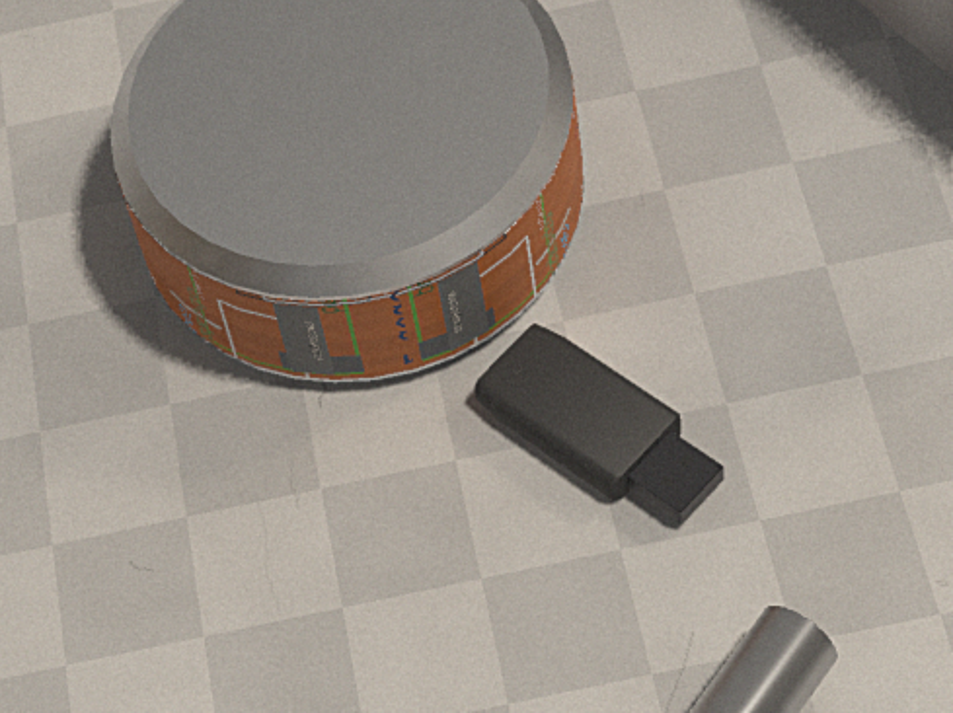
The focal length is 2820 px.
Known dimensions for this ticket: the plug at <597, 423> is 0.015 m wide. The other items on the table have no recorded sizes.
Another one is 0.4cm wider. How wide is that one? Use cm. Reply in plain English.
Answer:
That comes to 1.9cm.
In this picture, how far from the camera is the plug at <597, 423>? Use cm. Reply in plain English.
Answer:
37.6cm.
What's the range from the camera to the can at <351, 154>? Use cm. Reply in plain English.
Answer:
That's 38.2cm.
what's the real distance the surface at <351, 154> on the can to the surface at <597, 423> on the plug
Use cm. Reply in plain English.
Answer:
4.9cm
